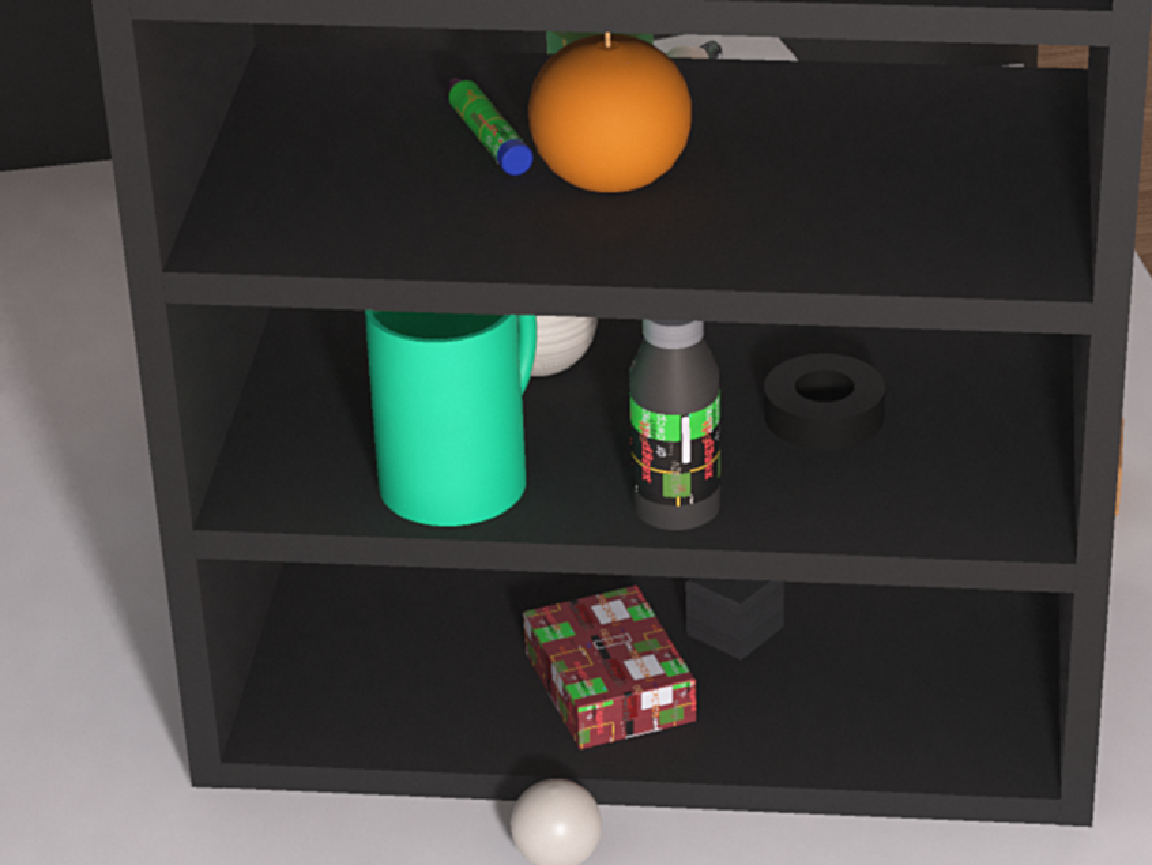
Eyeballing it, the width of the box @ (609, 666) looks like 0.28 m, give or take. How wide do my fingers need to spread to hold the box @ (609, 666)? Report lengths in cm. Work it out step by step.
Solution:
Depth ≈ 186.1 cm
Endpoints: (543, 682), (675, 650)
Size in the image = sqrt((675 - 543)^2 + (682 - 650)^2) = 136 px
Focal length ≈ 3400 px
True size = depth * size in the image / focal length = 186.1 * 136 / 3400 = 7.4 cm
